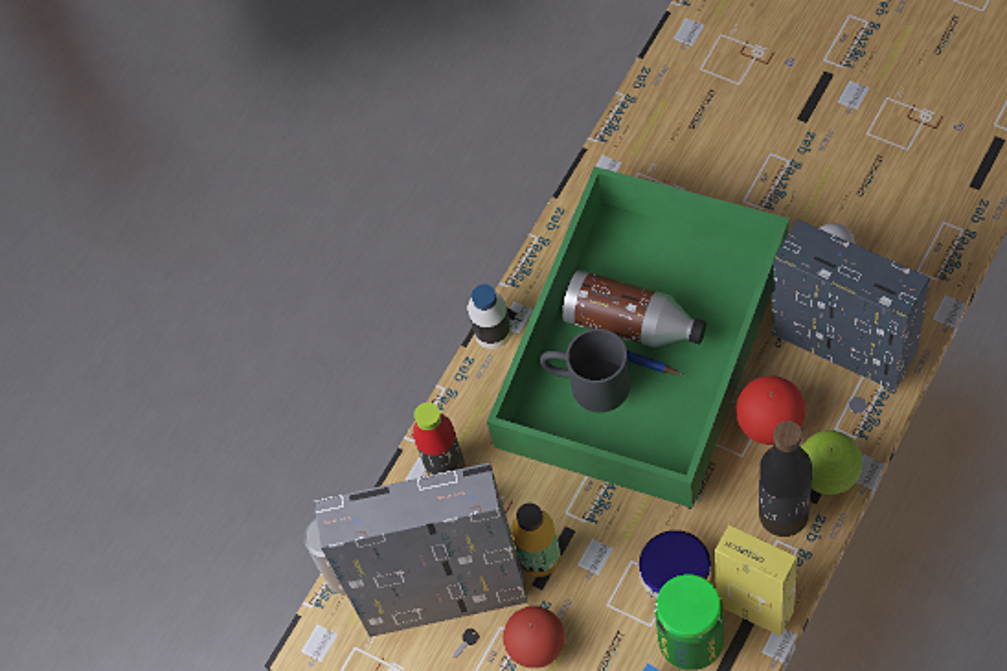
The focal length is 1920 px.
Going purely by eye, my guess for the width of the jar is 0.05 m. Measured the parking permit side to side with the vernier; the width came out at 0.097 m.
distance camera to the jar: 2.14 m
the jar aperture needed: 0.07 m
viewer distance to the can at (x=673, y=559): 2.27 m
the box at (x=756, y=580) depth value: 2.13 m
